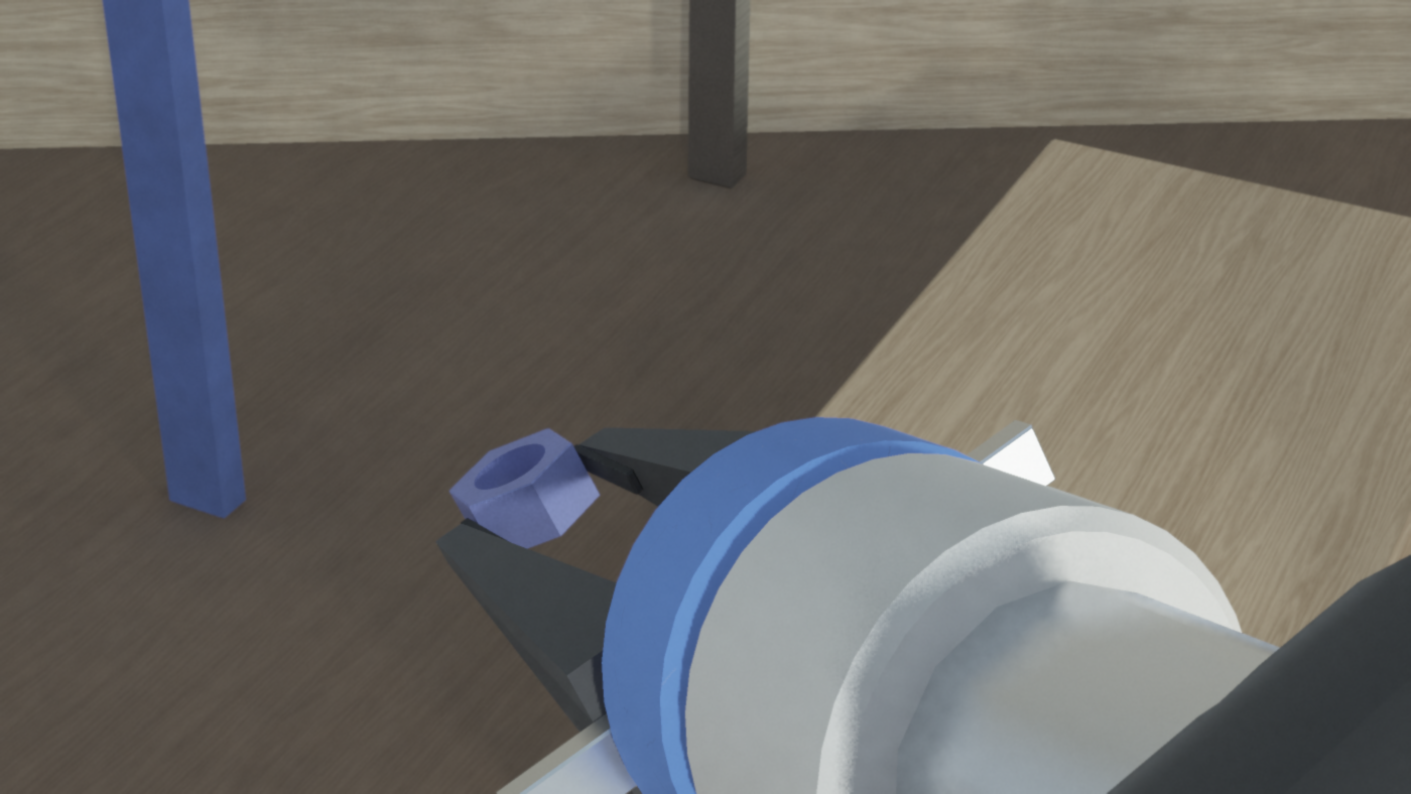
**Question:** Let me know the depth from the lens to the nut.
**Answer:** 49.4cm

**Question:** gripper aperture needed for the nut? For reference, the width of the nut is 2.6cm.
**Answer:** 2.6cm

